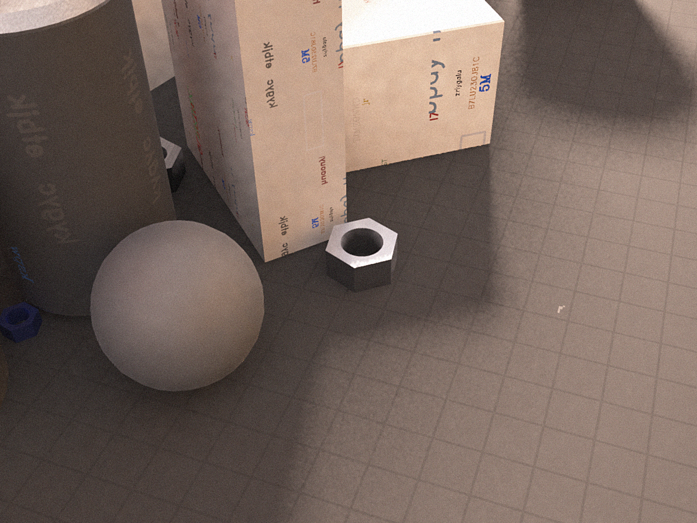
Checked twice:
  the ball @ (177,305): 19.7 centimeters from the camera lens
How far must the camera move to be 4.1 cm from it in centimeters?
15.6 cm
